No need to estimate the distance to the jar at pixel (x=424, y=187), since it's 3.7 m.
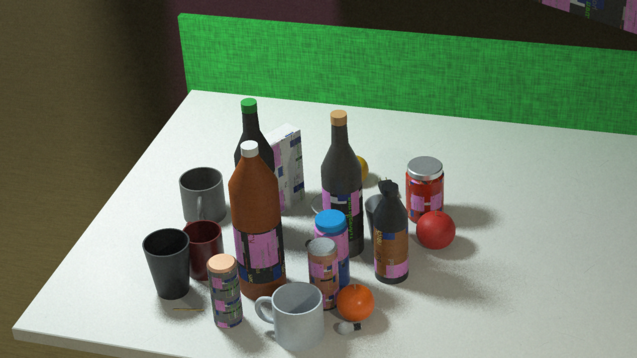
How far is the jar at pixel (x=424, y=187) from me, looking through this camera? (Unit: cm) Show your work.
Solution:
Distance ~ 370.0 cm, as given
Answer: 370.0 cm
